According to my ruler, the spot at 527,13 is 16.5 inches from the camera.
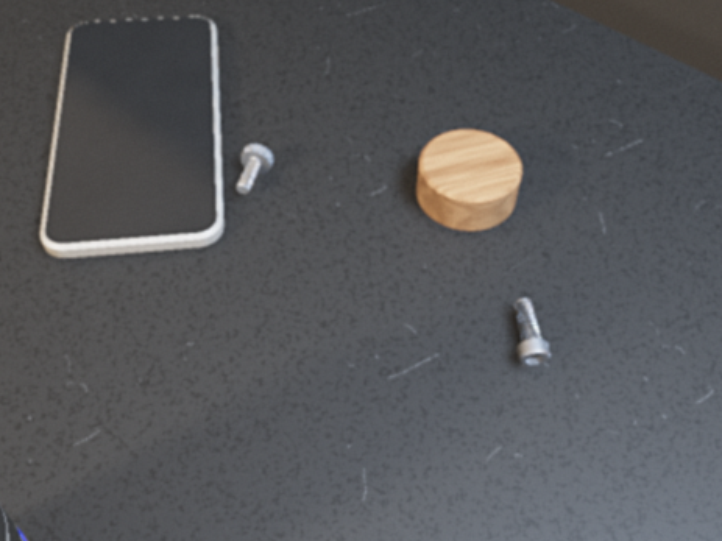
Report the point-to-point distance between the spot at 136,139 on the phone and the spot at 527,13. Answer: 7.7 inches
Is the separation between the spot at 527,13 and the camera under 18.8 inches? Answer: yes
